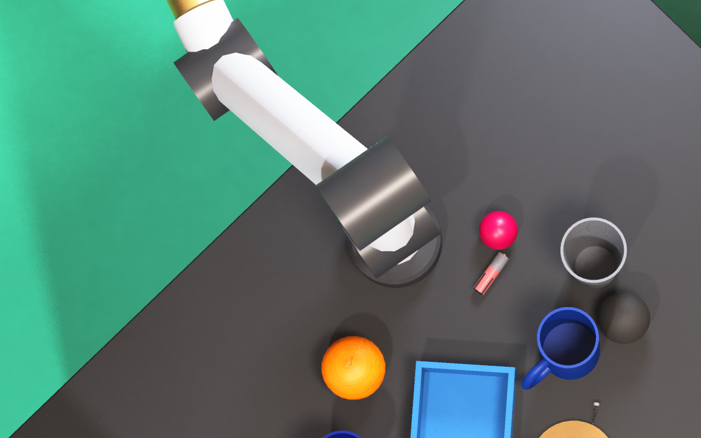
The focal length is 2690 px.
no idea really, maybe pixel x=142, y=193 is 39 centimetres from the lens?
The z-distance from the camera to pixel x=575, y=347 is 296 centimetres.
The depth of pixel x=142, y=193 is 395 centimetres.
